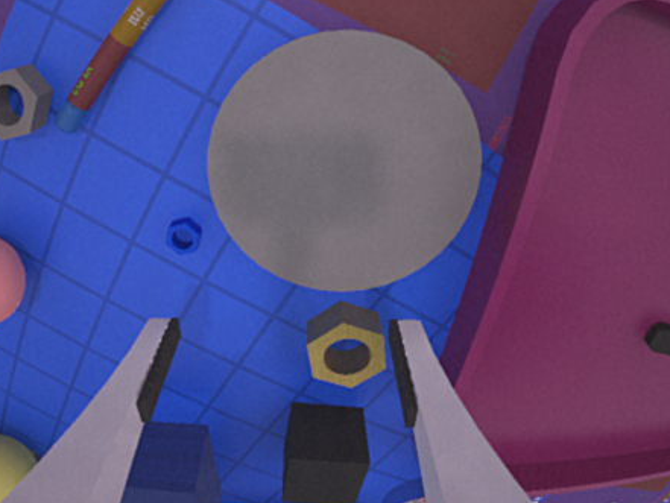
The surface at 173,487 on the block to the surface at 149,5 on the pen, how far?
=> 0.207 meters.
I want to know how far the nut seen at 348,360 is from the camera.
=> 0.217 meters.
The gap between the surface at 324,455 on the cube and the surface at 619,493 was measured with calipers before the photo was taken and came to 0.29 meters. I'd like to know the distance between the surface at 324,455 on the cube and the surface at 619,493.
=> 0.29 meters.
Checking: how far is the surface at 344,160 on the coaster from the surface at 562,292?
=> 0.124 meters.
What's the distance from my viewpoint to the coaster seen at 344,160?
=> 0.18 meters.
